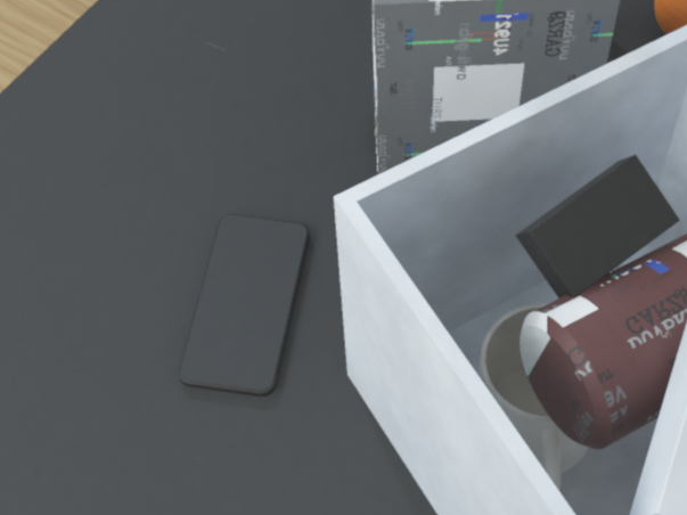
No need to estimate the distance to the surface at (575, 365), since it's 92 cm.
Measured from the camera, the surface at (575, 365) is 92 cm away.
